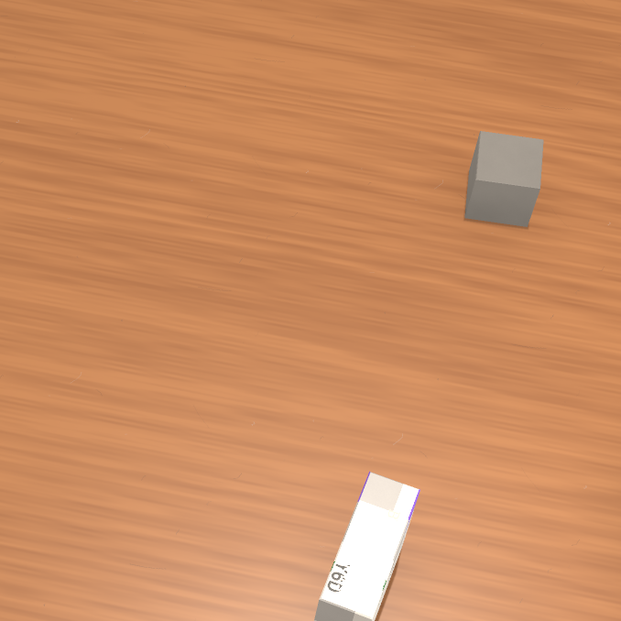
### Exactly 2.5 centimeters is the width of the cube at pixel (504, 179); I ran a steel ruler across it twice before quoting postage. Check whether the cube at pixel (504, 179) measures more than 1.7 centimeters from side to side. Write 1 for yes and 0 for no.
1

